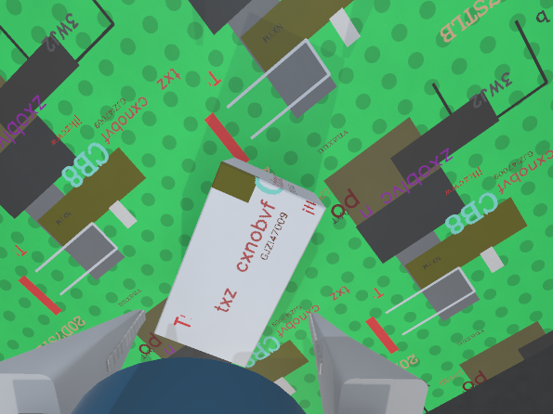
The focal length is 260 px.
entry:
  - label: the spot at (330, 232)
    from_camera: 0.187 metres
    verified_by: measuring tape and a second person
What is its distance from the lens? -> 0.187 metres
